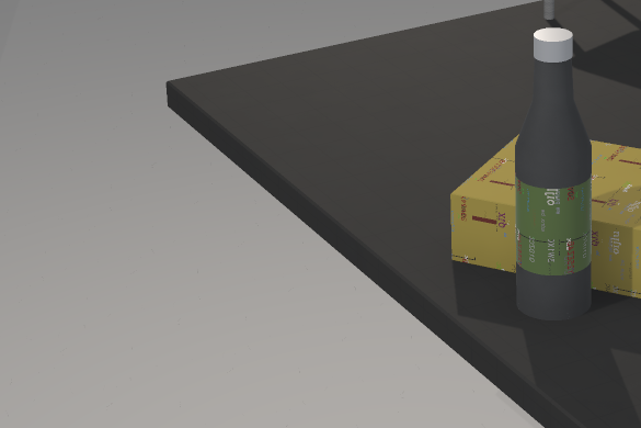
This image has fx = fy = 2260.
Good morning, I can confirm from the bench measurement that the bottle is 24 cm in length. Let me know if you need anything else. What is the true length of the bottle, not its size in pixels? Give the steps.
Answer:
Physical size = 24.0 cm (as stated)
No estimate is needed, so the answer is 24.0 cm.
